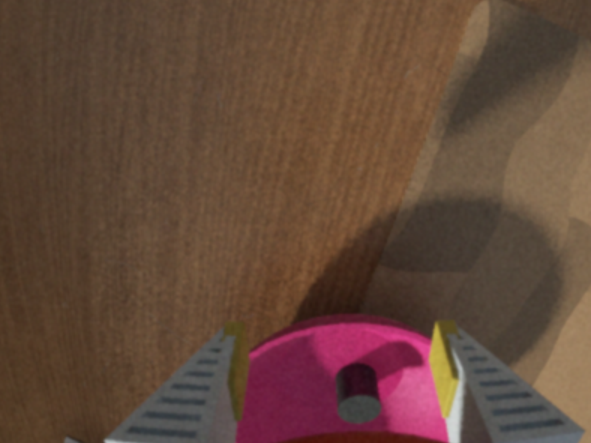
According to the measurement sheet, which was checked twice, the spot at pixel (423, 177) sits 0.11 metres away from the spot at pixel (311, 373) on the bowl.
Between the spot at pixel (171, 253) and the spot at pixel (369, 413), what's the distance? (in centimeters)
11.6 centimetres
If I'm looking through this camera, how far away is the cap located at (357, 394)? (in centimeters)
20.8 centimetres
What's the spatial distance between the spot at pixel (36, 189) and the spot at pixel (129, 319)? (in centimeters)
7.5 centimetres
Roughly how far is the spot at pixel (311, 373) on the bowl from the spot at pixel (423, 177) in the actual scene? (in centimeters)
11 centimetres
